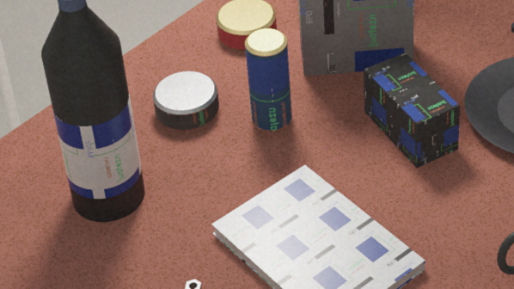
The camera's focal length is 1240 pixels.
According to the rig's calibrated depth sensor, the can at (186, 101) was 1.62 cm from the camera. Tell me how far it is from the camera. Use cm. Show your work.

1.62 cm can't be right, so I'll go by the picture.
Real size ≈ 8.5 cm
Endpoints: (153, 100), (218, 100)
Size in the image = 218 - 153 = 65 px
Depth = focal length × real size / size in the image = 1240 × 8.5 / 65 = 162.2 cm
